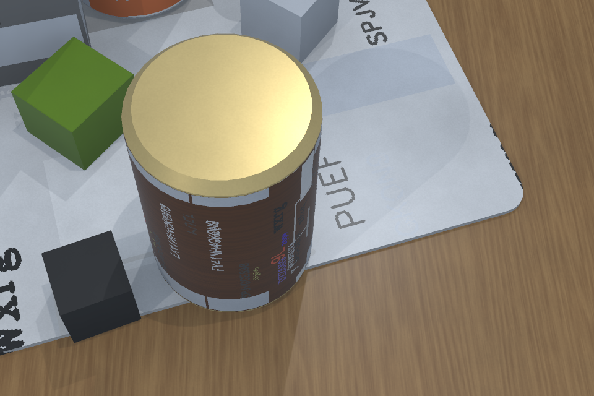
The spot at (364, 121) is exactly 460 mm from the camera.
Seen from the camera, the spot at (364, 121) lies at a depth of 460 mm.
